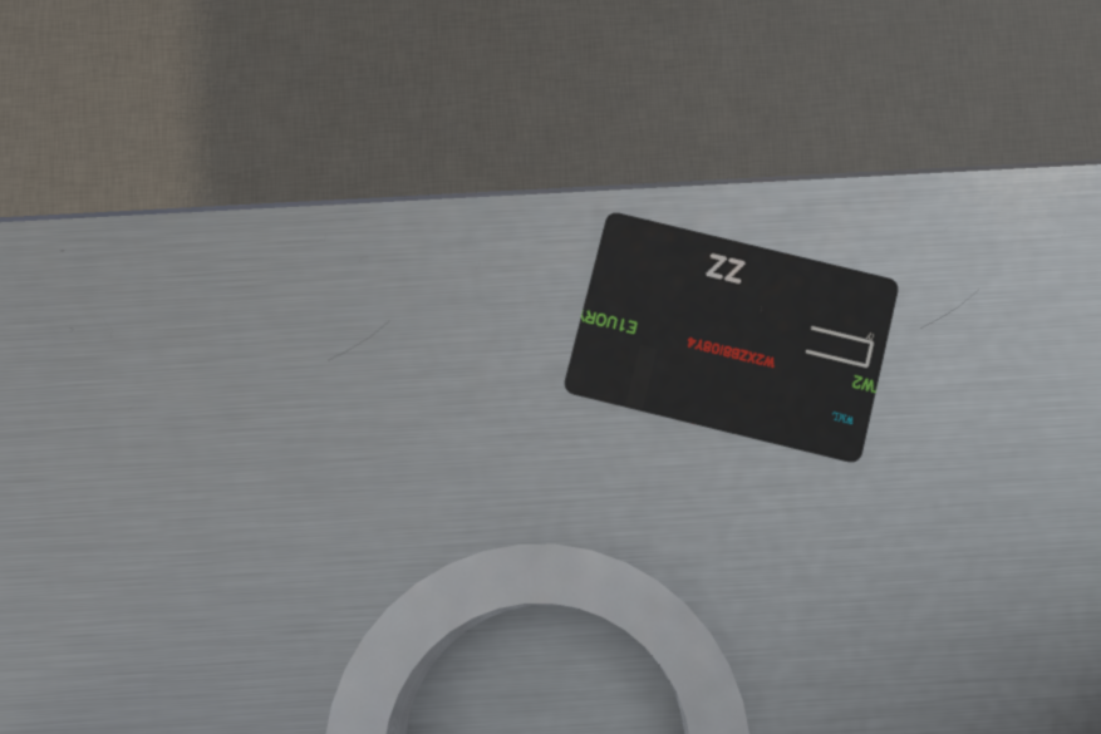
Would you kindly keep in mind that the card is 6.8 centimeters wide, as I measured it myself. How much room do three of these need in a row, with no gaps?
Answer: 20.4 centimeters.
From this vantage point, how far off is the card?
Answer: 65.5 centimeters.
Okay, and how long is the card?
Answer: 10.8 centimeters.
